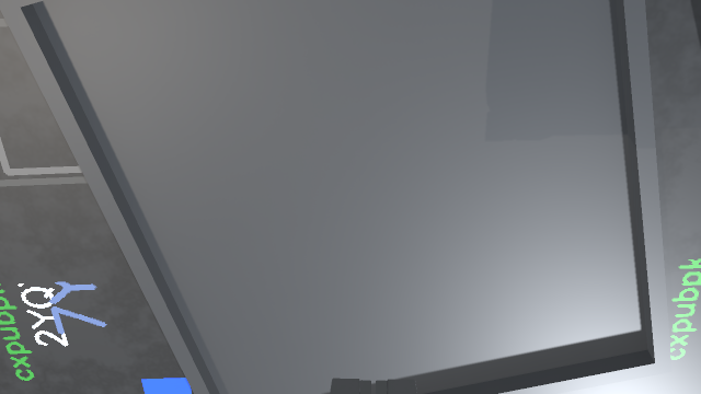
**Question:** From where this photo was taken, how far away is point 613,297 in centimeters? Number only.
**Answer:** 25.4

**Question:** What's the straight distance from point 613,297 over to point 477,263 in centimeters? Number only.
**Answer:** 5.3

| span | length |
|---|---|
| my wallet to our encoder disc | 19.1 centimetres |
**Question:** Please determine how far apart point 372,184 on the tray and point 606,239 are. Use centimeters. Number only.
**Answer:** 8.4

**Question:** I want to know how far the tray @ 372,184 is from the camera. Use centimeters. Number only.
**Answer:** 23.3

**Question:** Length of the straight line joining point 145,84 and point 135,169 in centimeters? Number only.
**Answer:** 3

